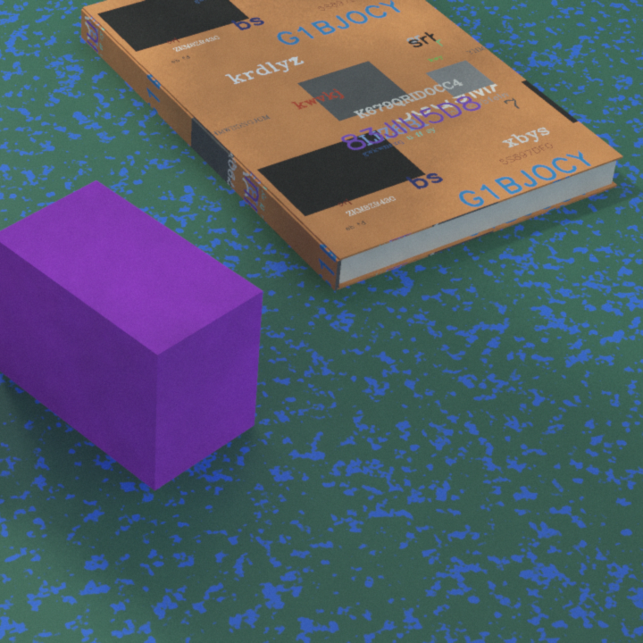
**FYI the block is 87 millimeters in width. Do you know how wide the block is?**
87 millimeters.

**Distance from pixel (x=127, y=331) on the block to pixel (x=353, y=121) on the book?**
~239 millimeters.

